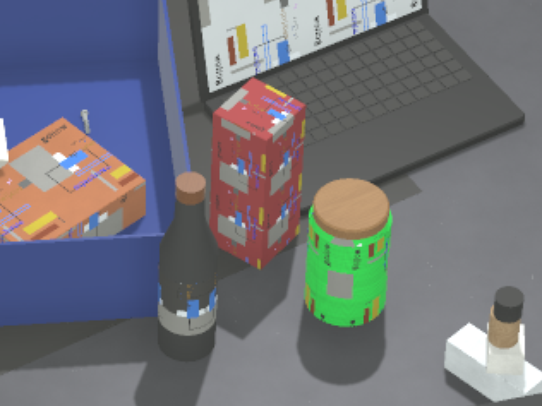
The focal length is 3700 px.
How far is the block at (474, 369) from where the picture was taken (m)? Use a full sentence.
Along the camera's viewing axis, the block at (474, 369) is 3.8 metres out.
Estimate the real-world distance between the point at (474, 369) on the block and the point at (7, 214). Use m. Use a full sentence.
Between the point at (474, 369) on the block and the point at (7, 214), the distance is 0.52 metres.
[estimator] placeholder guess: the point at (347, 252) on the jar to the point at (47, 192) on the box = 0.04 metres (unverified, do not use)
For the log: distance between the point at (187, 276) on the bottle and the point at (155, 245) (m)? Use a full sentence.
The Euclidean distance from the point at (187, 276) on the bottle to the point at (155, 245) measures 0.07 metres.
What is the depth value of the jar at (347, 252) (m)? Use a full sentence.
The z-distance from the camera to the jar at (347, 252) is 3.79 metres.
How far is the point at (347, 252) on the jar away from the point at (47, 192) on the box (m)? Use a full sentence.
Going straight from the point at (347, 252) on the jar to the point at (47, 192) on the box covers 0.35 metres.
